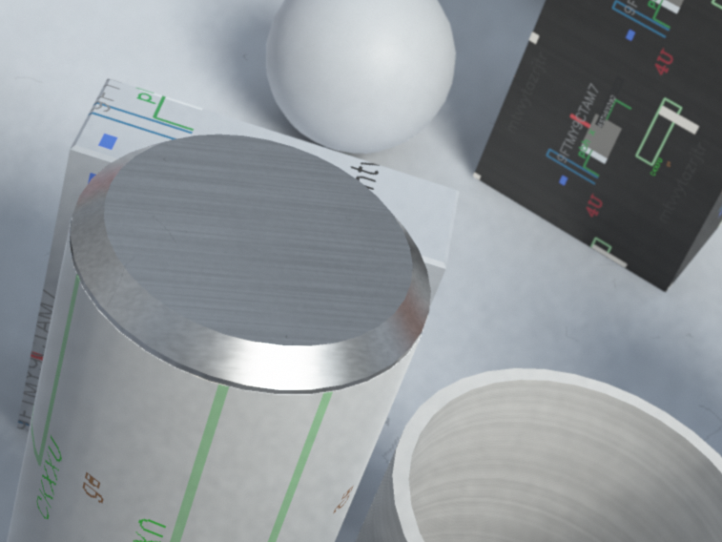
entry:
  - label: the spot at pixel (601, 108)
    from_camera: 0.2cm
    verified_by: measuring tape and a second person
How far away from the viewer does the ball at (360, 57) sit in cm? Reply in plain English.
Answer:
I'd estimate 43cm.
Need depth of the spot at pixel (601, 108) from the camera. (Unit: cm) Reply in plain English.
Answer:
About 44.3cm, going by the photo. Is 0.2cm a typo?
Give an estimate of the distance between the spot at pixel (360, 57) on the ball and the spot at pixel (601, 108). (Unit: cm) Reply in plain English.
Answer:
About 7.2cm apart.
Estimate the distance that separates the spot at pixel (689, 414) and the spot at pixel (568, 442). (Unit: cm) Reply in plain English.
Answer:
12cm or so.
